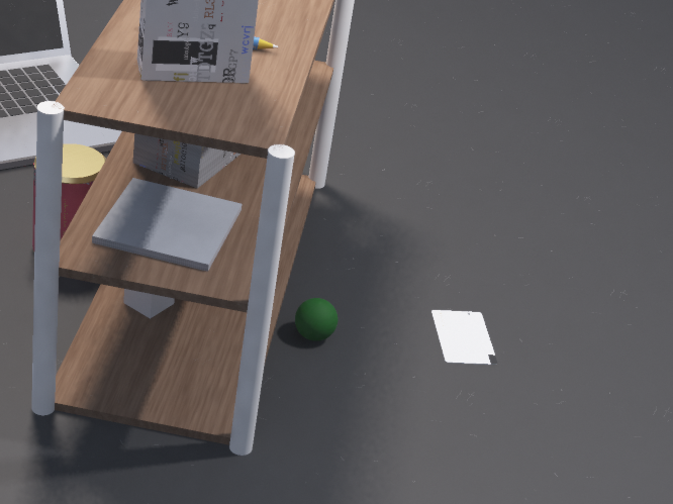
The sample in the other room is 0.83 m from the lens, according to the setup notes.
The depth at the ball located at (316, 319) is 1.31 m.
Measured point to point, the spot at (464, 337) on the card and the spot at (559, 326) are 0.11 m apart.
